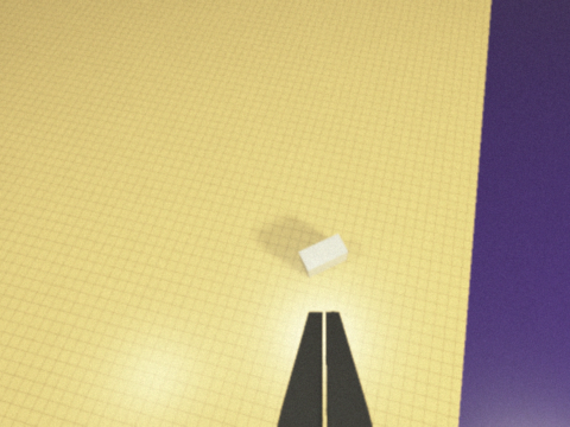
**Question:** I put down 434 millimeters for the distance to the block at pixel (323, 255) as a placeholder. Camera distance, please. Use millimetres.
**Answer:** 366 millimeters

